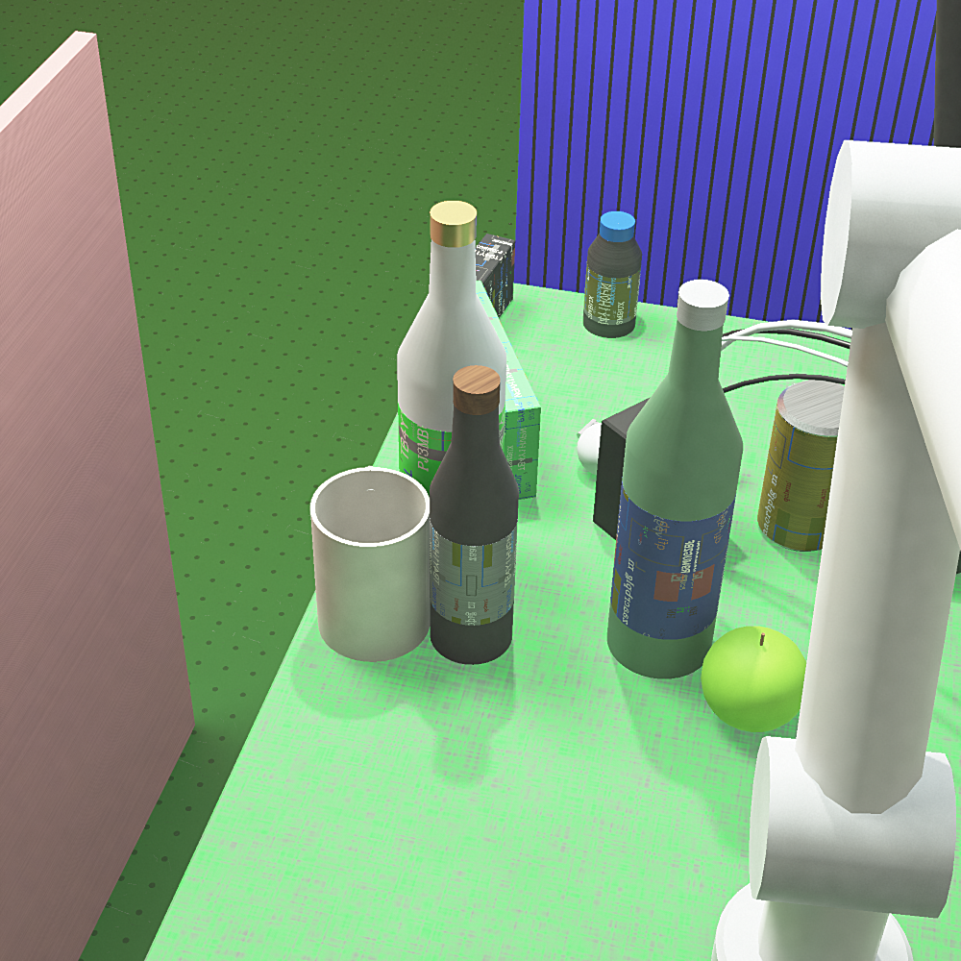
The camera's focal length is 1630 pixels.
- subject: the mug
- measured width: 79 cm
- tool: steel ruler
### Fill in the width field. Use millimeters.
Roughly 79 mm. The 79 cm figure must have the wrong number or unit.

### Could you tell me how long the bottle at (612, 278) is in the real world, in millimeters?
115 mm.

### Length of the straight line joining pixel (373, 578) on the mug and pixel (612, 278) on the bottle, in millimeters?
443 mm.

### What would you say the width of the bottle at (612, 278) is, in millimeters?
46 mm.

